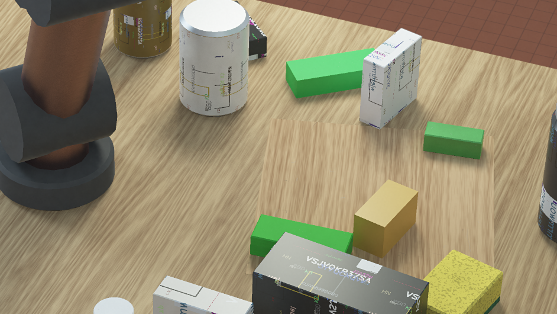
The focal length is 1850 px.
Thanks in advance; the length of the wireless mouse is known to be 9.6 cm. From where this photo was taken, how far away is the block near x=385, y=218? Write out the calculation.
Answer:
Real size ≈ 8.0 cm
Edge pixels: (357, 247), (412, 189)
Size in pixels = √((412 − 357)² + (247 − 189)²) = 80 px
Distance = focal length × real size / size in pixels = 1850 × 8.0 / 80 = 185.0 cm
